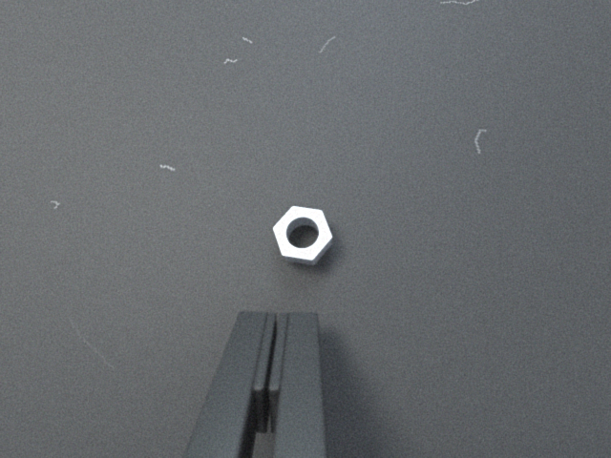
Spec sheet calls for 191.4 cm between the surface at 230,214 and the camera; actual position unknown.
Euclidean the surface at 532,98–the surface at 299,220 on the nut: 9.6 cm
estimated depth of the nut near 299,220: 11.7 cm
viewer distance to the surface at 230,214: 12.5 cm
